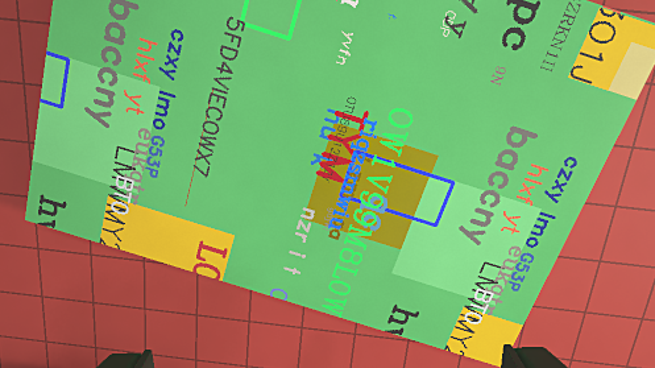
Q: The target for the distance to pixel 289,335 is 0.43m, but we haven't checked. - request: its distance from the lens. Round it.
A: 0.23m.
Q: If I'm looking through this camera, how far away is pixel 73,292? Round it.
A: 0.23m.
